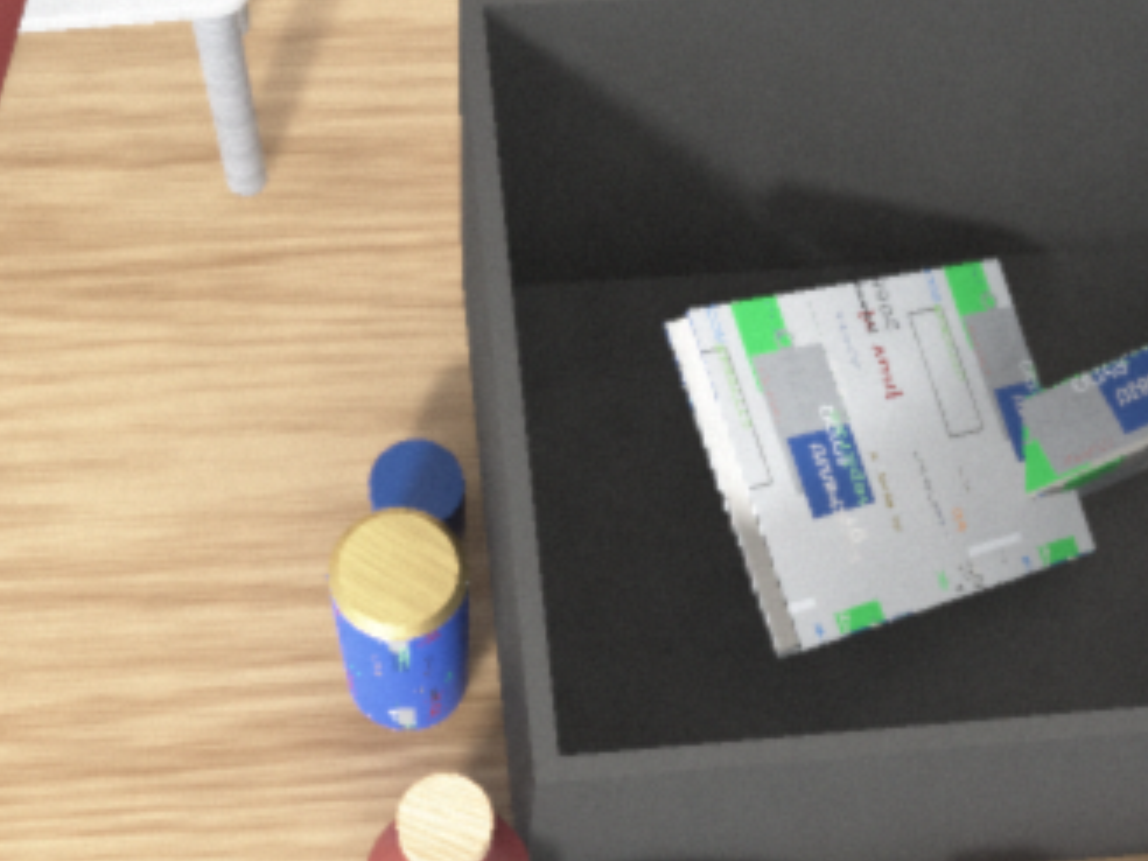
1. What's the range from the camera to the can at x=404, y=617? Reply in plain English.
Roughly 789 mm.
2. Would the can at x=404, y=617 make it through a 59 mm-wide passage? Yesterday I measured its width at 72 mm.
No.
